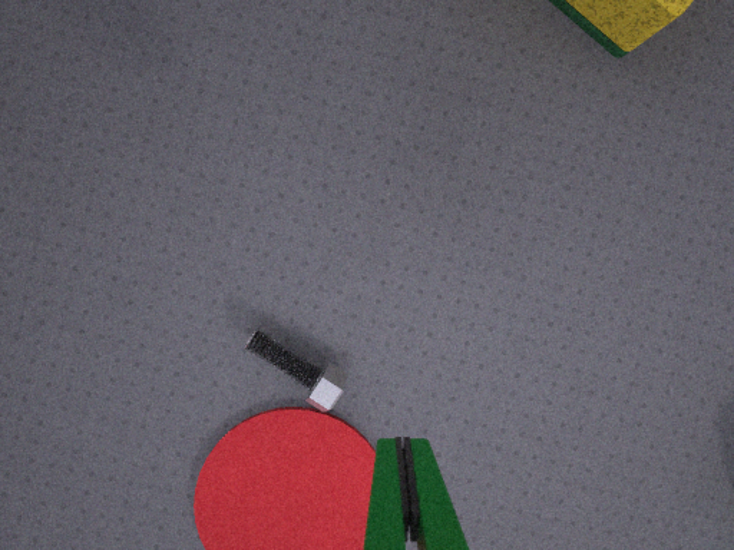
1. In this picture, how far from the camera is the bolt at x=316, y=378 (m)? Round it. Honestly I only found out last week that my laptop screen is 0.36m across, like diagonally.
0.2m
